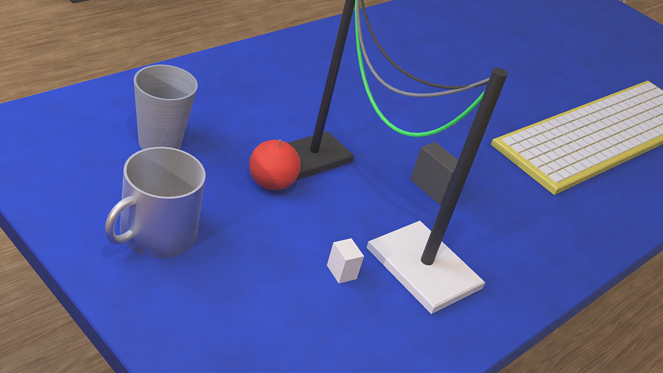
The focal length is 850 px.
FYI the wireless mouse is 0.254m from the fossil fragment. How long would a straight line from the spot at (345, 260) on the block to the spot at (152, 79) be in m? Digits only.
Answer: 0.361
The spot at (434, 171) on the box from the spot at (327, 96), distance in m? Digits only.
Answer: 0.179
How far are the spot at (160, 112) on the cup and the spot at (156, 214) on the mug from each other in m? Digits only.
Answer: 0.18
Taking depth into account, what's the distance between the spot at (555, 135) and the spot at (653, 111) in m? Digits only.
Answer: 0.239
